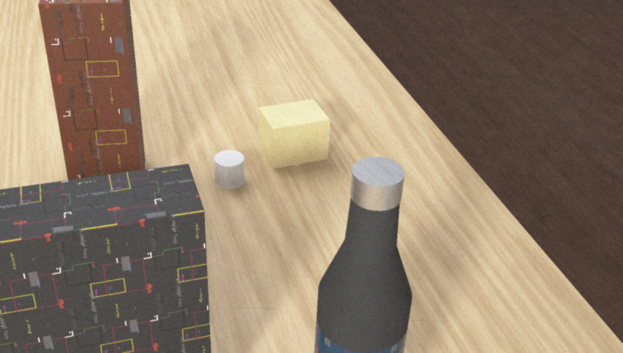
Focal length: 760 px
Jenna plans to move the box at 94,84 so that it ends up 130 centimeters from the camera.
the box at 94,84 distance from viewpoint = 71 centimeters
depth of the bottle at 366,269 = 45 centimeters
